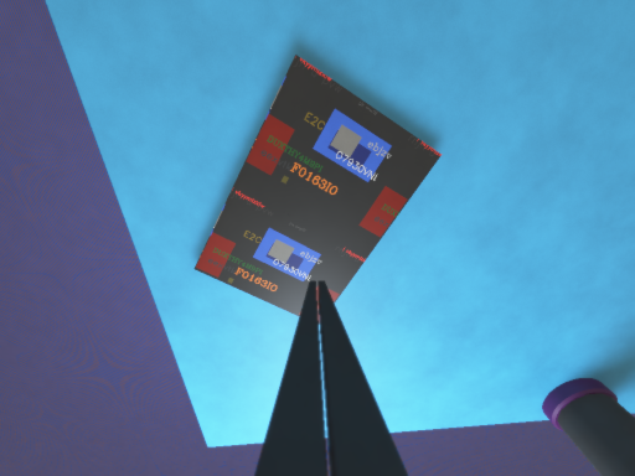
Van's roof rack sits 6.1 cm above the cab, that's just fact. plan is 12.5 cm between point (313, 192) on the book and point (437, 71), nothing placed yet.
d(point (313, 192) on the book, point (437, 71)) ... 15 cm
